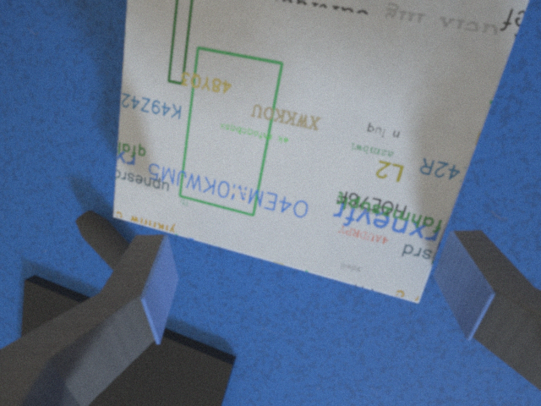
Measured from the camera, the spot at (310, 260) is 11.5 cm away.
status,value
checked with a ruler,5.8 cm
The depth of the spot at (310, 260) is 5.8 cm.
